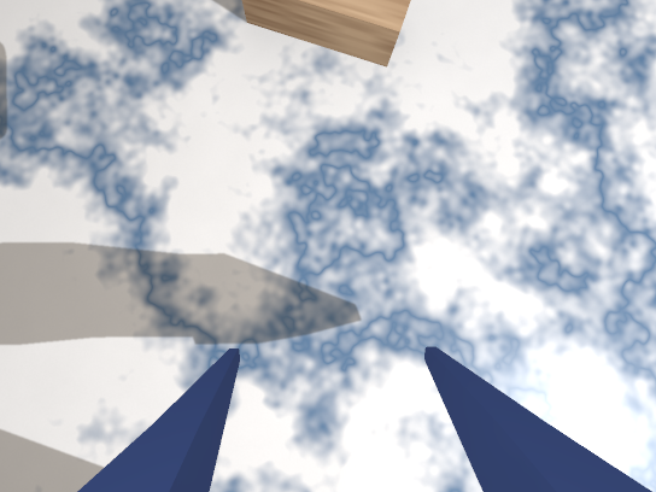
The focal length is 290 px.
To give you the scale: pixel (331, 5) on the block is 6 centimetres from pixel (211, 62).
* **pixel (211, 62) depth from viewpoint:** 14 centimetres
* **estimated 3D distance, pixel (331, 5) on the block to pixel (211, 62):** 6 centimetres
